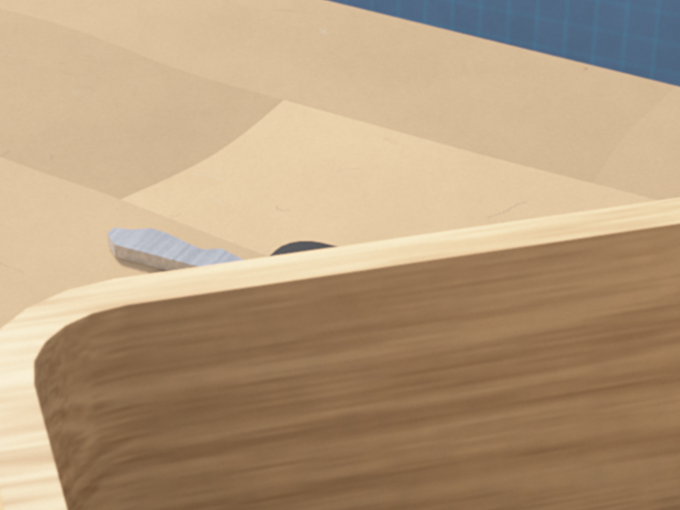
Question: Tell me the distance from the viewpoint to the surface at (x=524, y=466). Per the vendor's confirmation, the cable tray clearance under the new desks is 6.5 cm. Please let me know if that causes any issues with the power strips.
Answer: 23.2 cm.

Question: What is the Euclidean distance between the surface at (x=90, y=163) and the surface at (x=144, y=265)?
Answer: 3.9 cm.

